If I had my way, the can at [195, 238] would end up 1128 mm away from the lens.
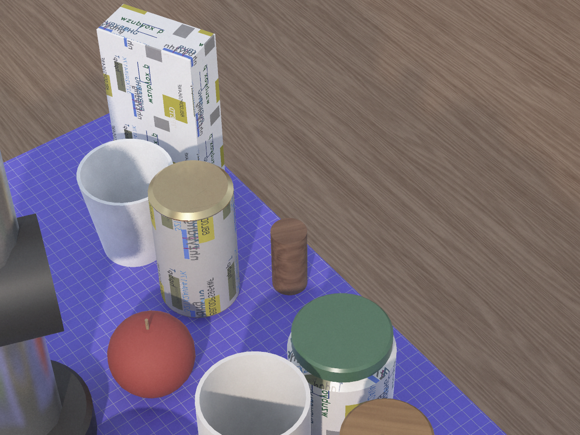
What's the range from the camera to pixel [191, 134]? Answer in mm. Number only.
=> 1039
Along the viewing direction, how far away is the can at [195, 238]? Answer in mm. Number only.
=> 952
